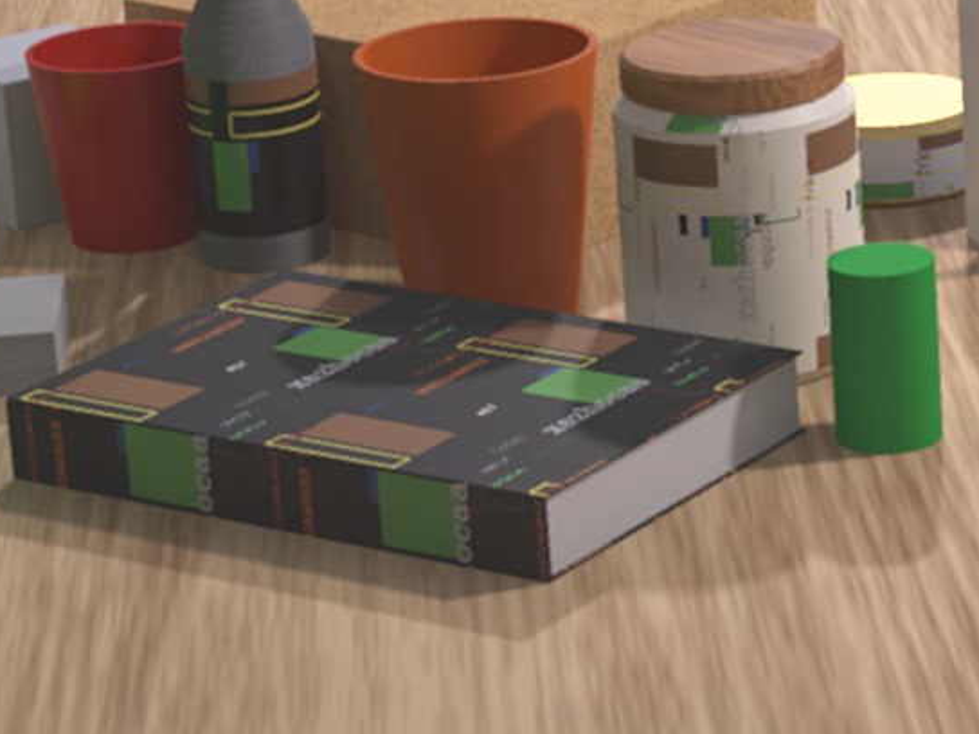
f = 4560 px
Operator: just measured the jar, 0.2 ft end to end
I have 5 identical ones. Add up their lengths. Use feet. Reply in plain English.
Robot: Going by the figure you gave, it's 1 ft.
